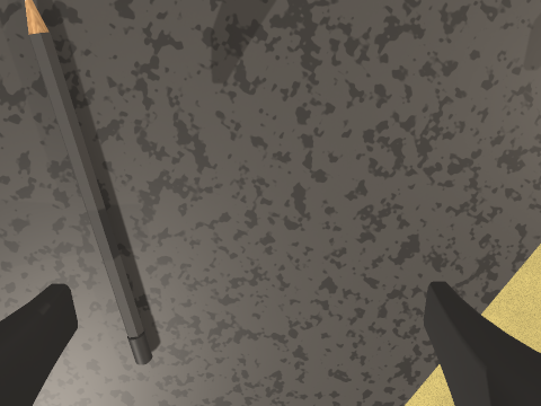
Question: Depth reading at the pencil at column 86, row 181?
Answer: 170 mm

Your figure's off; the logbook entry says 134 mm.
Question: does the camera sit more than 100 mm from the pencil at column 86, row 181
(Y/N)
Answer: Y

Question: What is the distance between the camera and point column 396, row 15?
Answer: 124 mm

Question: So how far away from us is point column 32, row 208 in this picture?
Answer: 142 mm

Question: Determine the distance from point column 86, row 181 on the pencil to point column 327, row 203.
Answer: 71 mm

